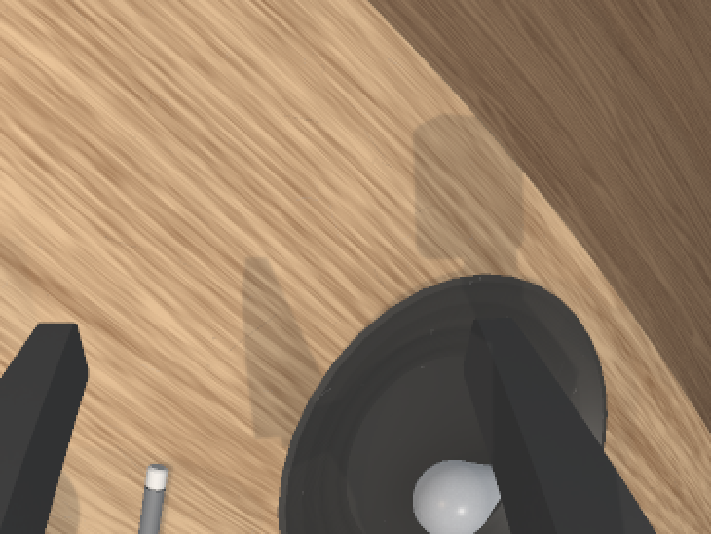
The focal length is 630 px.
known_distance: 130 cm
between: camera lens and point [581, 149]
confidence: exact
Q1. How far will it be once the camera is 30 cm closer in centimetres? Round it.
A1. 100 cm

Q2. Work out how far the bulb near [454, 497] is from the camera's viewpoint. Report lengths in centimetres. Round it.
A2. Approx. 24 cm

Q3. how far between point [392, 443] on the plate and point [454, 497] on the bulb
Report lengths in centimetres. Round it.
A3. Approx. 4 cm

